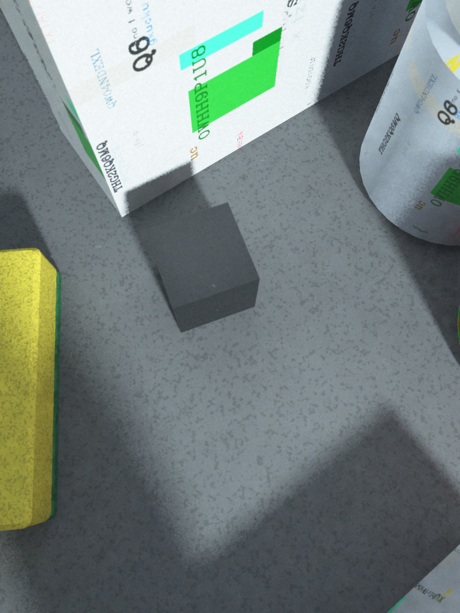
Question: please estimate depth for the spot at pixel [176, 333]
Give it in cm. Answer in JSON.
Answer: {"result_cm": 21.9}

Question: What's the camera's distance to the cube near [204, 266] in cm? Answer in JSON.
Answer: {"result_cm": 19}

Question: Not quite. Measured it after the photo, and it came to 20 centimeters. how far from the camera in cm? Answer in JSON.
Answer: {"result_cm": 20}

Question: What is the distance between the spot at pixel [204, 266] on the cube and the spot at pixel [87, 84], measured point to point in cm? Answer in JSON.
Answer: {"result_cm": 7.9}

